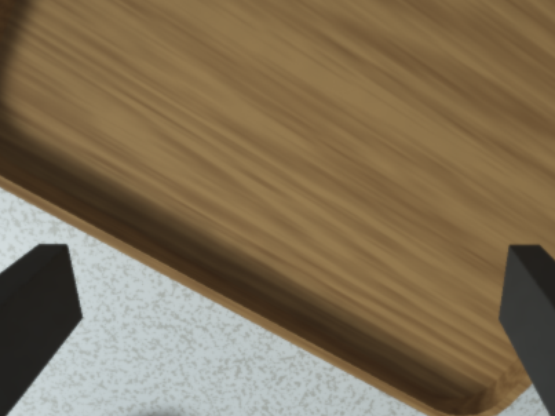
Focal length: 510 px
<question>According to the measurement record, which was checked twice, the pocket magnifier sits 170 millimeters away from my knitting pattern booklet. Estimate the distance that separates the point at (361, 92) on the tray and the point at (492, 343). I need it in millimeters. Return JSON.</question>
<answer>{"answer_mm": 156}</answer>
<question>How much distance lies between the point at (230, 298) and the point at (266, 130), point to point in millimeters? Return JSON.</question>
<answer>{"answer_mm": 88}</answer>
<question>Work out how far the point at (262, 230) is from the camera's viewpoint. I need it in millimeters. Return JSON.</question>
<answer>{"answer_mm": 260}</answer>
